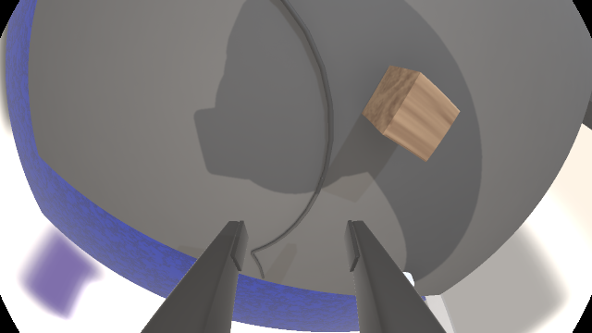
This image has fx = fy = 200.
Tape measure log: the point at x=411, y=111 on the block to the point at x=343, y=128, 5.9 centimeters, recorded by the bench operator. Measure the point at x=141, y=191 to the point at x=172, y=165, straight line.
approx. 7 centimeters
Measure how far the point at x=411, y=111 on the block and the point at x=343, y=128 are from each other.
5.9 centimeters
